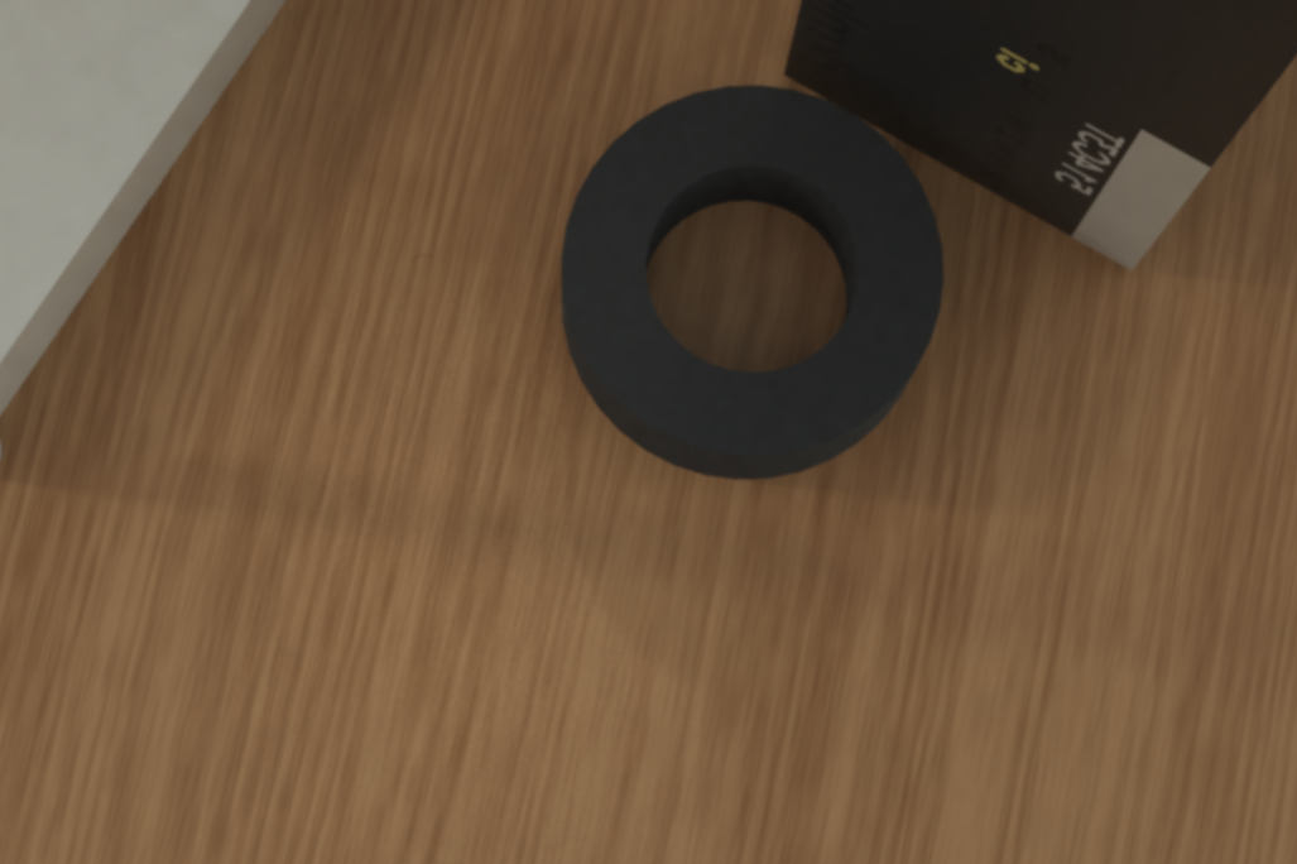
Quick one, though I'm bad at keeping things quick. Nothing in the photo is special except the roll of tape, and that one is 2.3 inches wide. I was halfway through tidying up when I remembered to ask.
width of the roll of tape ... 2.3 inches
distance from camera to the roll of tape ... 17.6 inches
